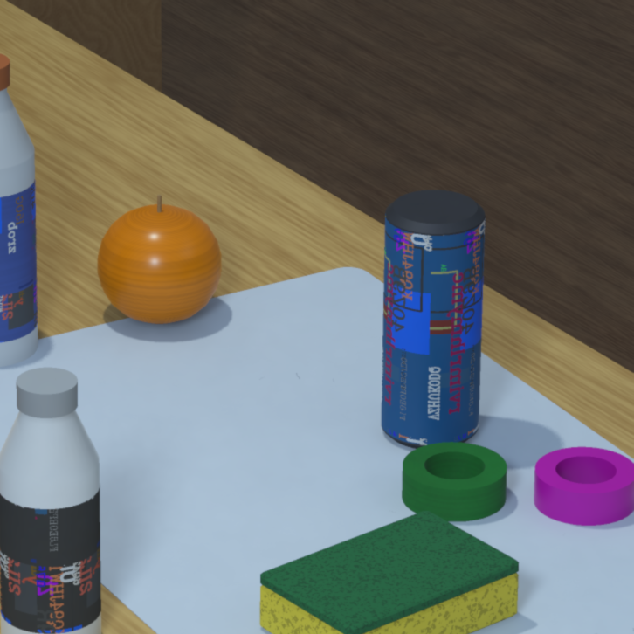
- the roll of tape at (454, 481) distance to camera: 2.31 m.
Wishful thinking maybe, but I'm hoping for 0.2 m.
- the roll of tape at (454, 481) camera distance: 2.31 m.
